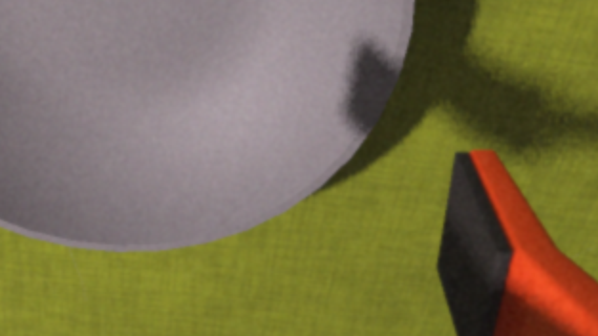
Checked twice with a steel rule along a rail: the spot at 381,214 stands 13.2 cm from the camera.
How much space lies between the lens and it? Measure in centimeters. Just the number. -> 13.2
